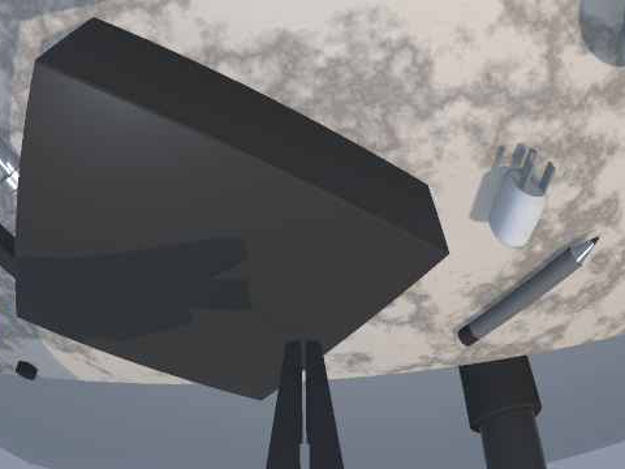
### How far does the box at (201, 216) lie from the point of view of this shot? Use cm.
That's 16.5 centimeters.

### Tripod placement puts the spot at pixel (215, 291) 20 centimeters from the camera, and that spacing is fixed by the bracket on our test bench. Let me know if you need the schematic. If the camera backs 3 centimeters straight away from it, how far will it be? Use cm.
That would be 23 centimeters.

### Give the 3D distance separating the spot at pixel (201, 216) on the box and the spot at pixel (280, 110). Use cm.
Straight line: 5.9 centimeters.

